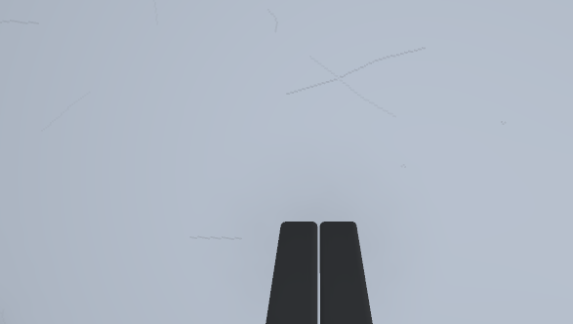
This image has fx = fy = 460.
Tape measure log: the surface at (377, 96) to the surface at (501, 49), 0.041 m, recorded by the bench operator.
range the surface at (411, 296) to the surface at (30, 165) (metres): 0.125
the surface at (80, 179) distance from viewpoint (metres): 0.147
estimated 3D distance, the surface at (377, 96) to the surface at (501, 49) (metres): 0.041
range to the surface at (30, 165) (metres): 0.148
